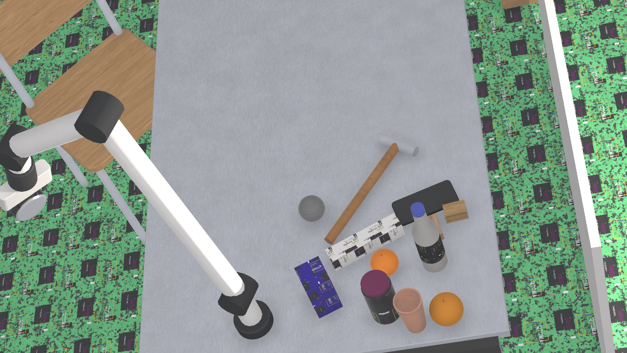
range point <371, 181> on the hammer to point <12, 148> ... 0.91 meters.
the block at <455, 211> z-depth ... 3.03 meters.
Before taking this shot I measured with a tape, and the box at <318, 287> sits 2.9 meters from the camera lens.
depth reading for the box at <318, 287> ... 2.9 meters.
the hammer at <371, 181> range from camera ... 3.15 meters.
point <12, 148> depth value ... 2.68 meters.
